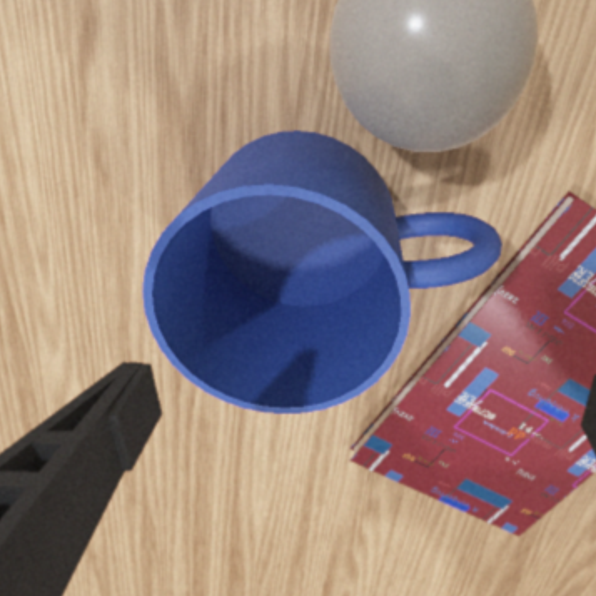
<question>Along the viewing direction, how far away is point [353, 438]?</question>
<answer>The camera is separated from point [353, 438] by 29.3 cm.</answer>
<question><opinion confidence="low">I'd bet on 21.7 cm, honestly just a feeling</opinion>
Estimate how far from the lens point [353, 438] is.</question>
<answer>Along the camera's viewing axis, point [353, 438] is 29.3 cm out.</answer>
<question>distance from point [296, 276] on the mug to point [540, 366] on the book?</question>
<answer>The vector from point [296, 276] on the mug to point [540, 366] on the book has a length of 13.1 cm.</answer>
